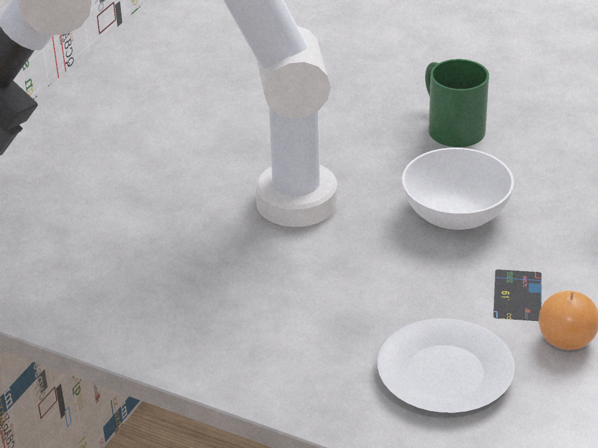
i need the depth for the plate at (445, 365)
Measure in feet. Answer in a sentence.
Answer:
The plate at (445, 365) is at a depth of 5.4 feet.
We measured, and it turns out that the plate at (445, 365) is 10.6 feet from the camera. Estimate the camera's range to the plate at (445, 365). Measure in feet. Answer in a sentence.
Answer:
The plate at (445, 365) is at a depth of 10.6 feet.
